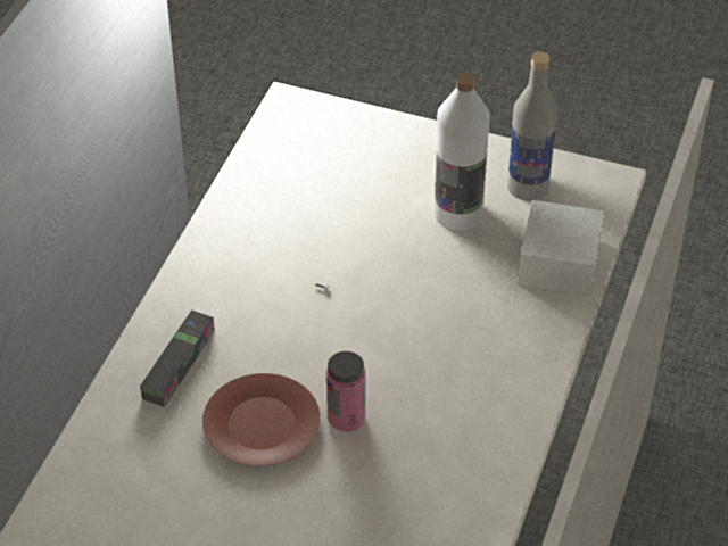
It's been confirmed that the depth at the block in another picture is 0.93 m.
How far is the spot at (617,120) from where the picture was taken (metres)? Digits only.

4.25

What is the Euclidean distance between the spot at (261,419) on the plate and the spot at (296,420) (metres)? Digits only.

0.06

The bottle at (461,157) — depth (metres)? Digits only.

2.87

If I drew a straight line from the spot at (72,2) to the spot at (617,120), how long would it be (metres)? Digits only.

1.8

